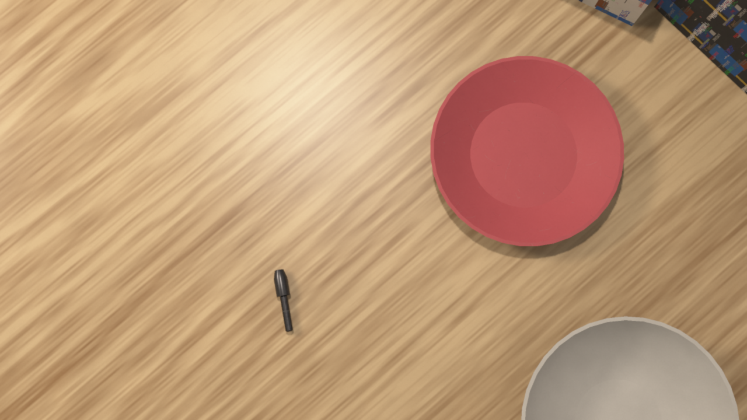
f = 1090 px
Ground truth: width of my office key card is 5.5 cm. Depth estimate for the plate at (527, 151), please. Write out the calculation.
Physical size ≈ 16.0 cm
Opposite edges: (430, 151), (623, 151)
Size in the image = 623 - 430 = 193 px
Distance = focal length × physical size / size in the image = 1090 × 16.0 / 193 = 90.4 cm
